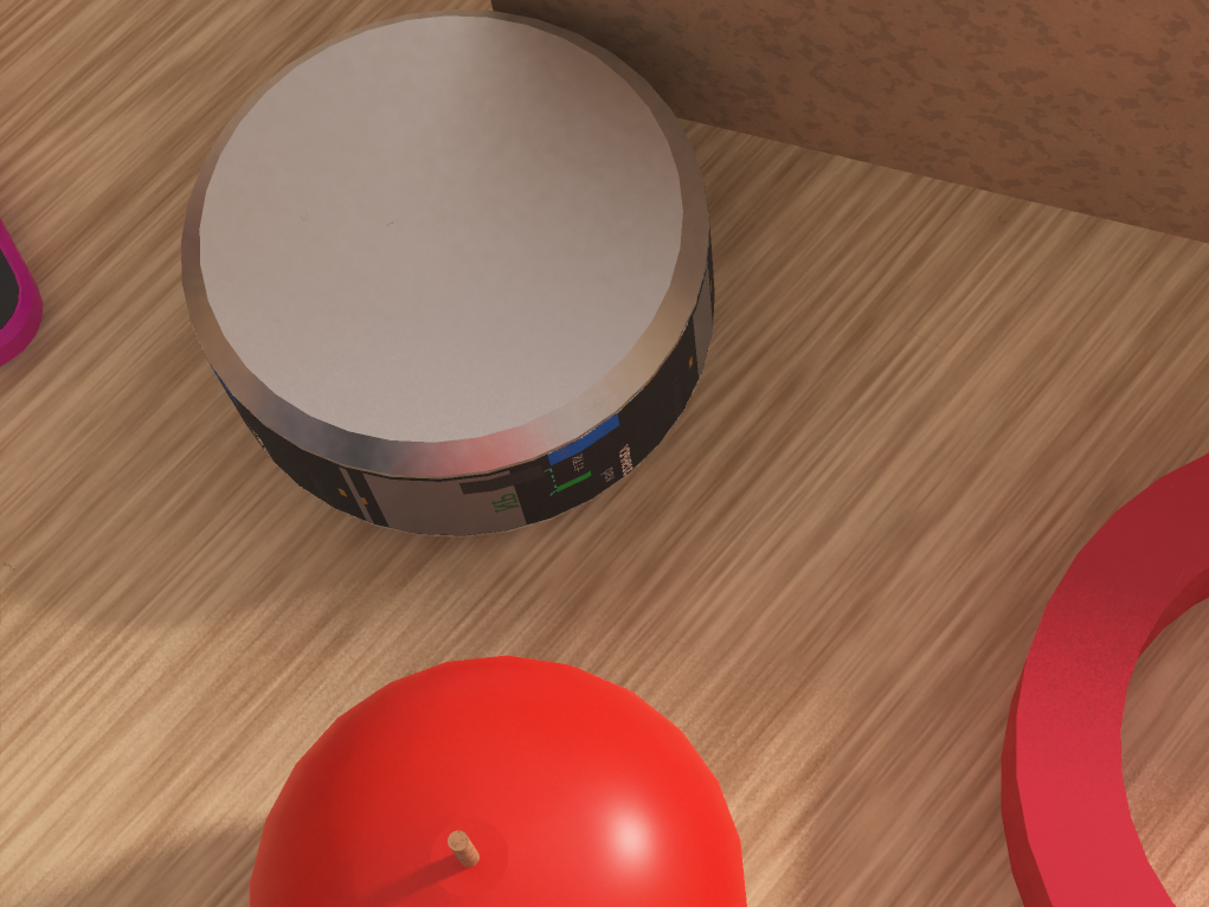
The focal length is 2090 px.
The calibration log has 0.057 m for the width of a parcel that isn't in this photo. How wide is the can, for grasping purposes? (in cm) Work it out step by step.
Distance from the camera ≈ 33.2 cm
Edges: (188, 304), (711, 243)
Apparent span = √((711 − 188)² + (304 − 243)²) = 527 px
Actual span = distance from the camera × apparent span ÷ focal length = 33.2 × 527 ÷ 2090 = 8.4 cm
